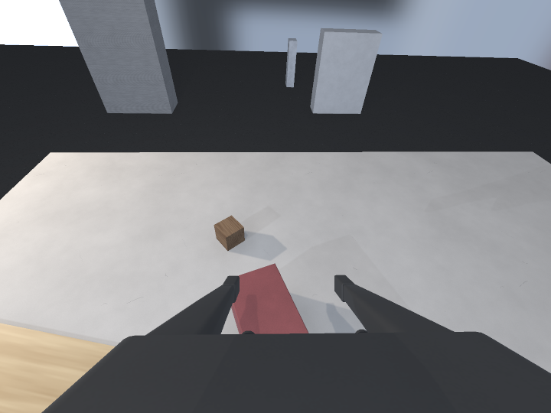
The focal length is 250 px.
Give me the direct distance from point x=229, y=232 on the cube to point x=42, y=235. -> approx. 24.3cm
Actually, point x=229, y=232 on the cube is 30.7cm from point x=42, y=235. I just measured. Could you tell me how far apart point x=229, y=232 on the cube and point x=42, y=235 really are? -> 30.7cm
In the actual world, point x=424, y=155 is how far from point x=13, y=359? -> approx. 80.2cm
